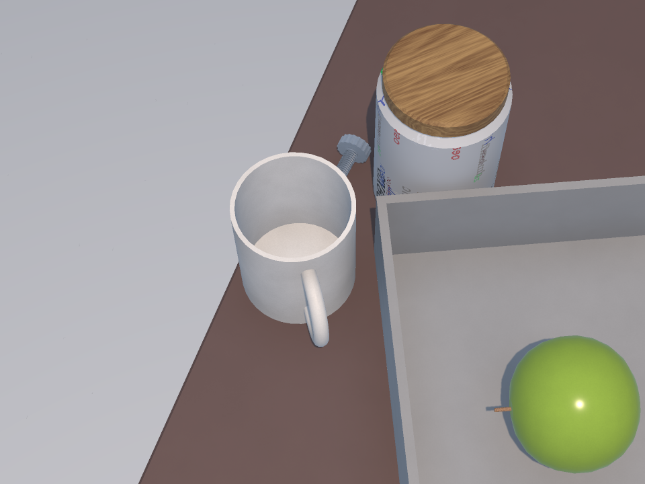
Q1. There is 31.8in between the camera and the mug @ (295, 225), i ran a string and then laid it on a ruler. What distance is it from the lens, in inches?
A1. 31.8in

